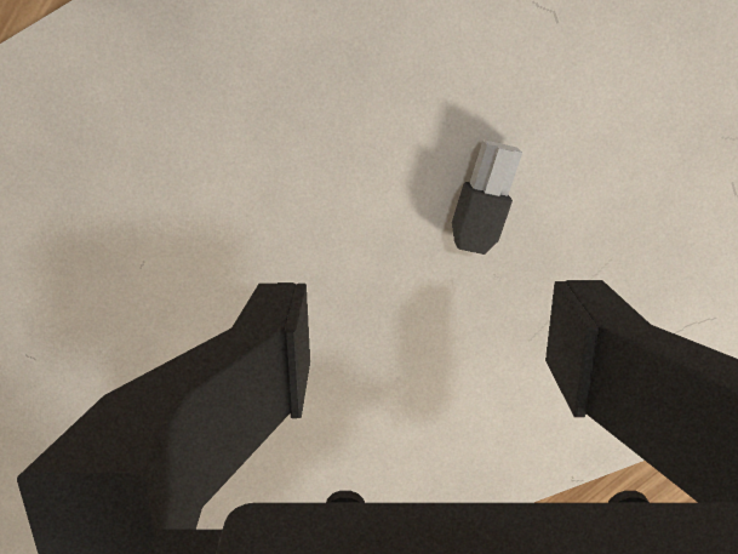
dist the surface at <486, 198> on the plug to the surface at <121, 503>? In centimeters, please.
14.6
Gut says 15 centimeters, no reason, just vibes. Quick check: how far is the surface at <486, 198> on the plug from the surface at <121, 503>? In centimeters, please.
14.6
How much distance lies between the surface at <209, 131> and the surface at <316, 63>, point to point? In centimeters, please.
4.1
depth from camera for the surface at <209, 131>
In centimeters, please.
19.6
